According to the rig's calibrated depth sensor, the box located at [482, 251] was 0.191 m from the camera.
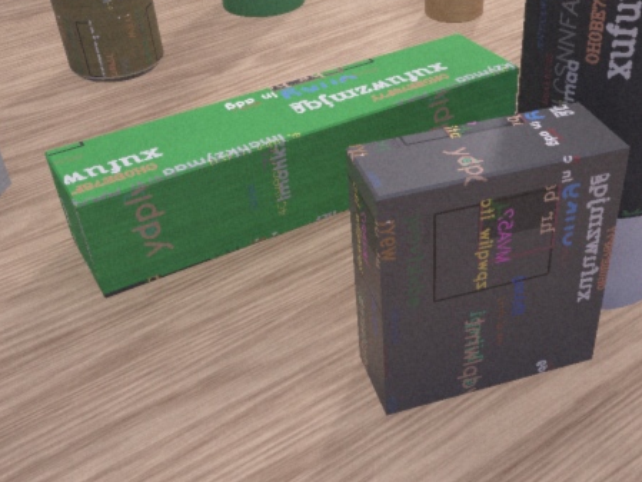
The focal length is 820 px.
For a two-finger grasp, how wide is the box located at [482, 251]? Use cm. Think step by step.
Depth = 19.1 cm, as given
Opposite edges: (355, 283), (613, 233)
Span in the image = √((613 - 355)² + (283 - 233)²) = 263 px
True span = depth · span in the image / focal length = 19.1 · 263 / 820 = 6.1 cm
